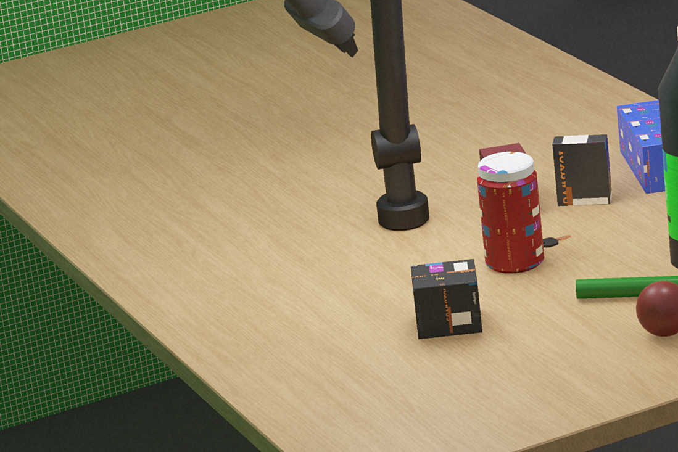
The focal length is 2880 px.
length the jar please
0.15m.
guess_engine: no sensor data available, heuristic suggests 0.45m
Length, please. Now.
0.15m.
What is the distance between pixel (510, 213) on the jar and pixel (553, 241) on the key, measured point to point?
0.13m.
